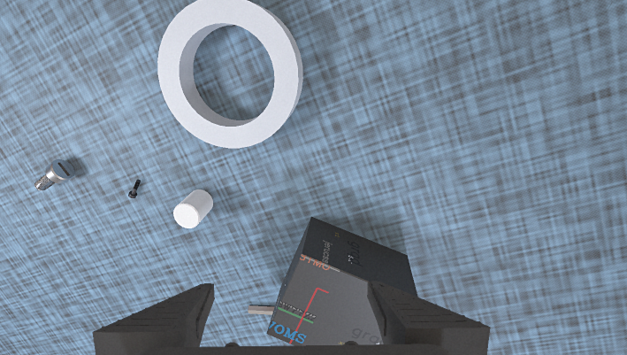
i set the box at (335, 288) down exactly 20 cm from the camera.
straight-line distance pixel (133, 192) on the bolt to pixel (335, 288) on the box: 16.5 cm.
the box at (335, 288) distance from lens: 20 cm.
